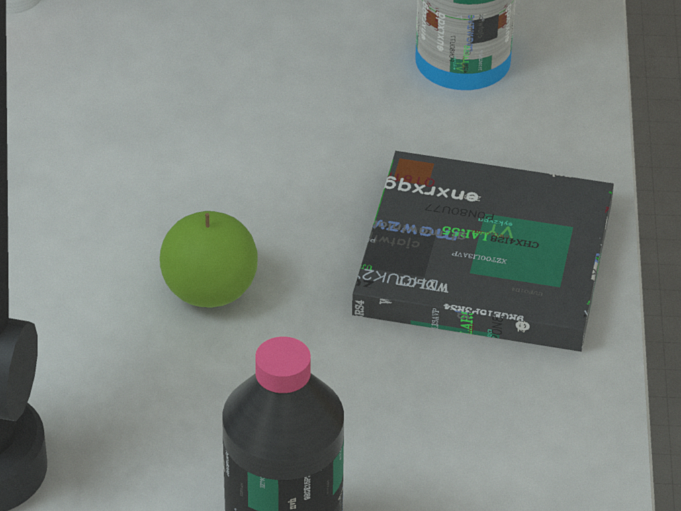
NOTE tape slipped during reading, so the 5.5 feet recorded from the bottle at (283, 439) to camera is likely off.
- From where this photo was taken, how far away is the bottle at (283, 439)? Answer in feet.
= 4.6
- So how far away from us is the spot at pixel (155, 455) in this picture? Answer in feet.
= 5.1
